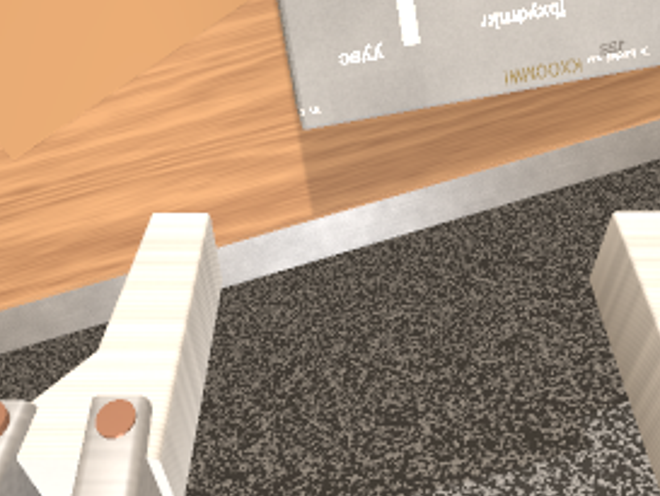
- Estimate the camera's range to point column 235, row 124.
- About 200 millimeters.
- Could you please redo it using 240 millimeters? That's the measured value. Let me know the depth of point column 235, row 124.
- 240 millimeters.
